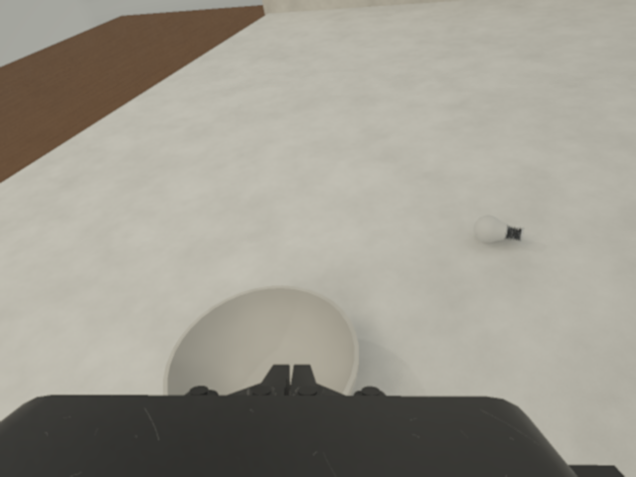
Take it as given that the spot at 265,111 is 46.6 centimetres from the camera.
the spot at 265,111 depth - 46.6 centimetres
